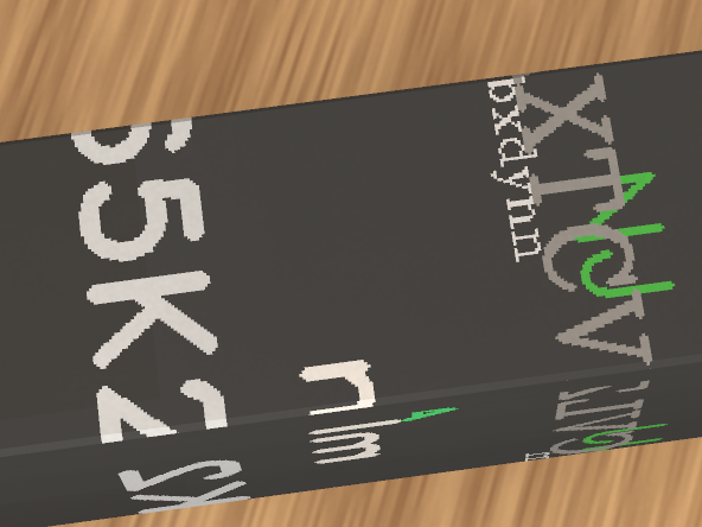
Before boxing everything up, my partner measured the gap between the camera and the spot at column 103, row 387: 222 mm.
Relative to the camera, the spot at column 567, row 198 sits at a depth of 226 mm.
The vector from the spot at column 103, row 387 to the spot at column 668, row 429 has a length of 59 mm.
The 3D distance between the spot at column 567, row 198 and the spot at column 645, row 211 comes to 7 mm.
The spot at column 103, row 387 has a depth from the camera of 222 mm.
